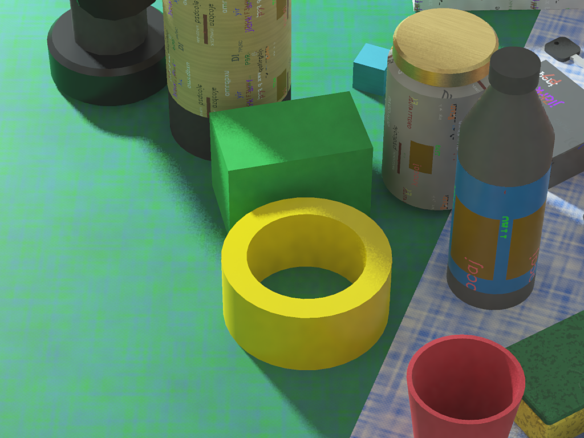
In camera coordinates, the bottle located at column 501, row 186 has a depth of 41.6 inches.
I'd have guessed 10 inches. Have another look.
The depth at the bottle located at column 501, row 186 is 41.6 inches.
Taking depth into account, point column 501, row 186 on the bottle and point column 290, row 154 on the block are 6.1 inches apart.
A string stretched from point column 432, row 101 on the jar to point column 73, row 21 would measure 11.5 inches.
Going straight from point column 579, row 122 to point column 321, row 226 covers 8.5 inches.
